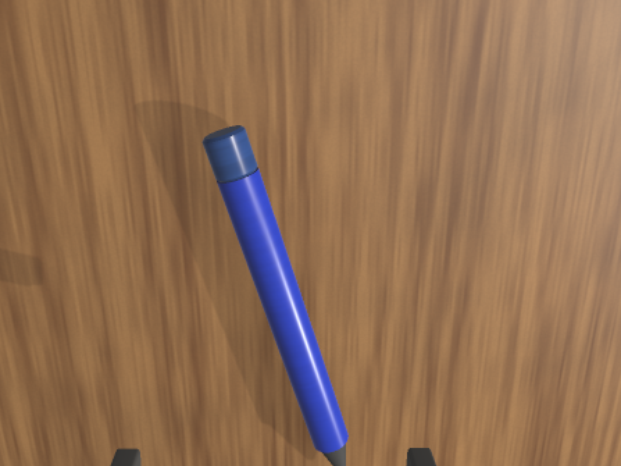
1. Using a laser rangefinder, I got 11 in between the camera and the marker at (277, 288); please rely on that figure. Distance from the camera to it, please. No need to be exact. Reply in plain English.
It's 11 in away.
